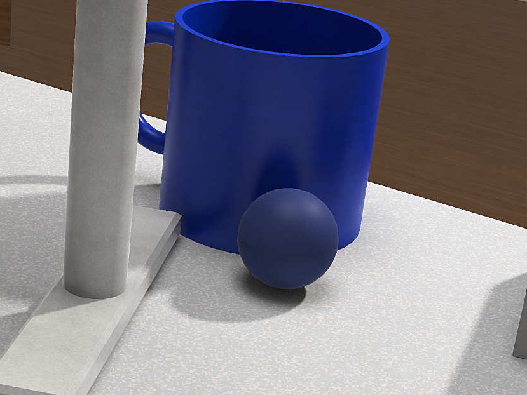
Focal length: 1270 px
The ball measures 39 mm across.
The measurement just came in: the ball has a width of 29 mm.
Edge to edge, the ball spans 29 mm.
